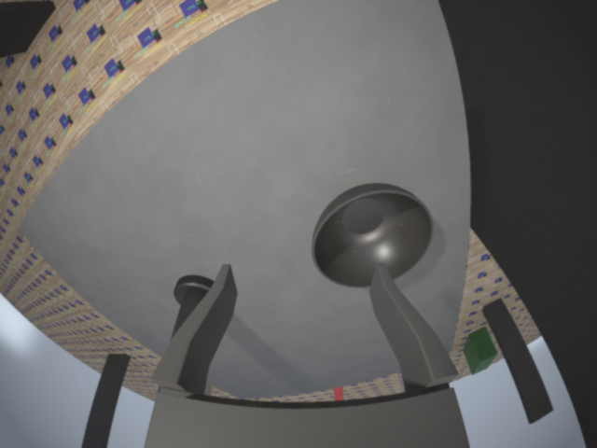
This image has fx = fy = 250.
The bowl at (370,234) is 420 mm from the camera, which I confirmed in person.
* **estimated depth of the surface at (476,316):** 2193 mm.
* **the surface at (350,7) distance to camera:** 222 mm.
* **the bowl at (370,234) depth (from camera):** 420 mm.
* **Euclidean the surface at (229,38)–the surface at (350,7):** 149 mm.
